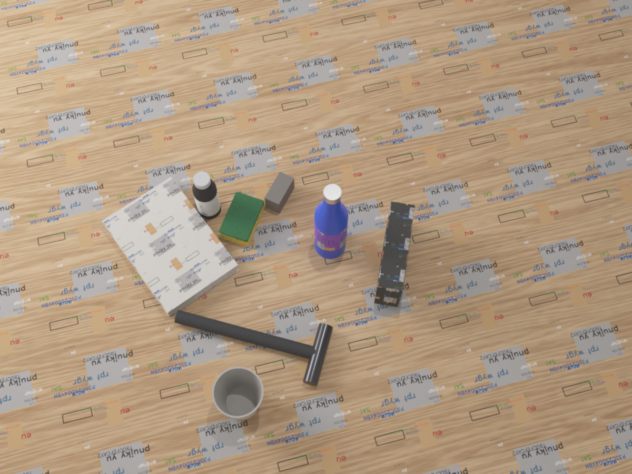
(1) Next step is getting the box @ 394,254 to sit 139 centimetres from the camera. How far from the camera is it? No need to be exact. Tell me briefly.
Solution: Around 151 centimetres.
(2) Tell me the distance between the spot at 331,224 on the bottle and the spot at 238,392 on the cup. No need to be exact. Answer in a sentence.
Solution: That's roughly 34 centimetres.
